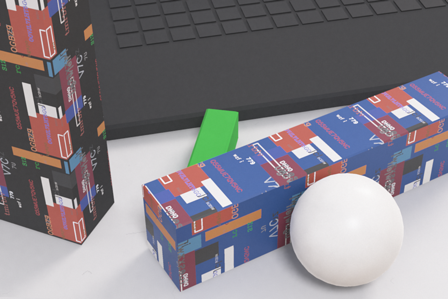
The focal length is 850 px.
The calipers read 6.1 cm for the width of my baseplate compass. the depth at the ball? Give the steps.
Actual size ~ 5.5 cm
Edges: (296, 255), (397, 204)
Size in the image = sqrt((397 - 296)**2 + (255 - 204)**2) = 113 px
Depth = focal length * actual size / size in the image = 850 * 5.5 / 113 = 41.4 cm
